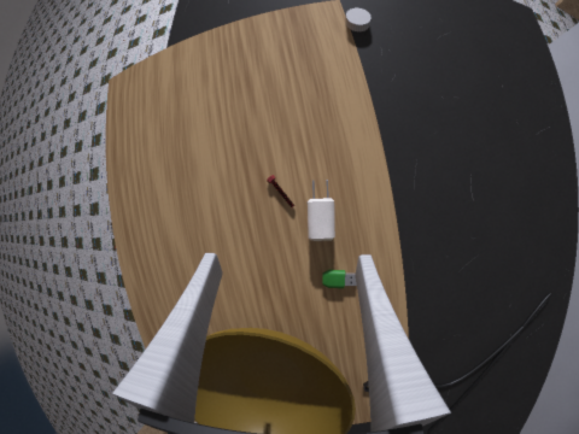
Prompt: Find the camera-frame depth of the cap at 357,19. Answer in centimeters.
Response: 21.8 cm

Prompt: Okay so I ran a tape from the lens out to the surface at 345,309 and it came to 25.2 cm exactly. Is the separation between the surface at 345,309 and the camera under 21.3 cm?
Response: No

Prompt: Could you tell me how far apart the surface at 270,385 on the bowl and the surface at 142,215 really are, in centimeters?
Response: 25.9 cm

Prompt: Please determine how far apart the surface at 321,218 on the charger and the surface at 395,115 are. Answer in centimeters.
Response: 13.4 cm

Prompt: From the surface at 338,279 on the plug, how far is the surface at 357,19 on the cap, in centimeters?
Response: 28.3 cm

